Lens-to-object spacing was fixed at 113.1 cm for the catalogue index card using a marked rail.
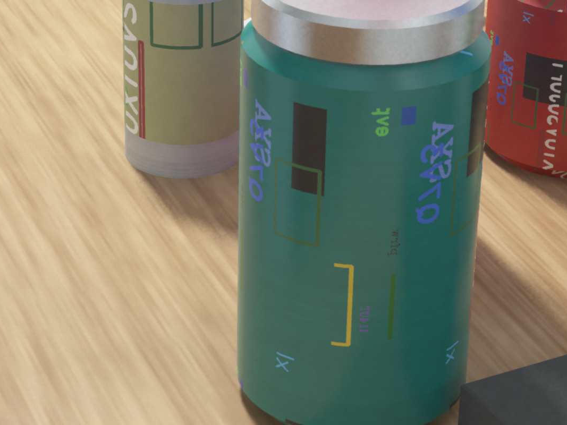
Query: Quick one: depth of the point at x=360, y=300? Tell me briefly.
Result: The point at x=360, y=300 sits about 58.5 cm away.
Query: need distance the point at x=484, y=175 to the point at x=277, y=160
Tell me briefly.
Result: That's roughly 22.9 cm.
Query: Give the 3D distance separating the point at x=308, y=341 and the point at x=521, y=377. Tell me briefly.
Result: They're about 7.2 cm apart.
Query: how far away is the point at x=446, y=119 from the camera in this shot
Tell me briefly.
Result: It's roughly 56.5 cm from the lens.
